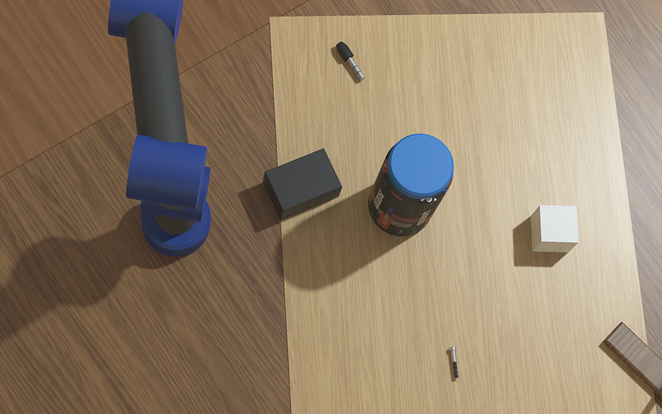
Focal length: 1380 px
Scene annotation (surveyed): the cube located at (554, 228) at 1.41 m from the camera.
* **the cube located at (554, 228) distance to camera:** 1.41 m
